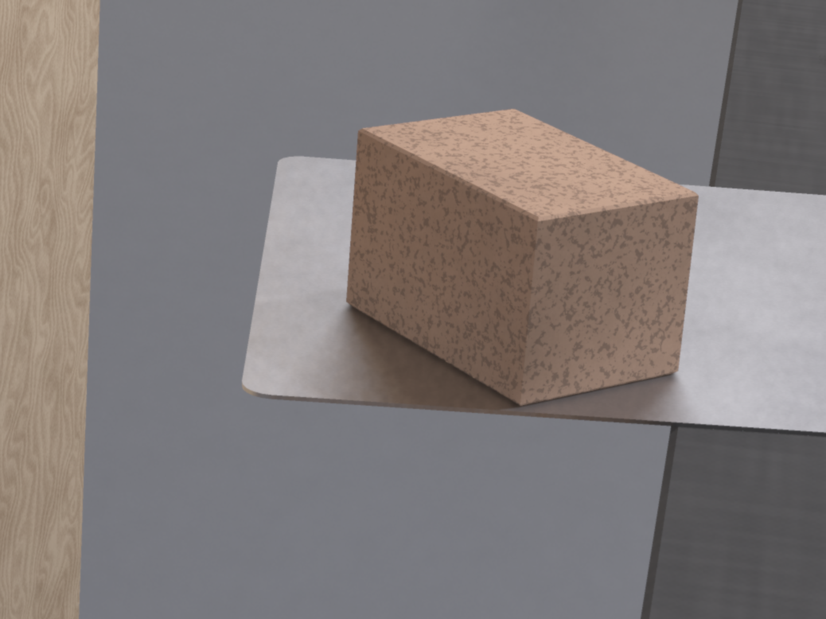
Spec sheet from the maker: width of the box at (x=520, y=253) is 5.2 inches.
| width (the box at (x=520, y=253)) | 5.2 inches. |
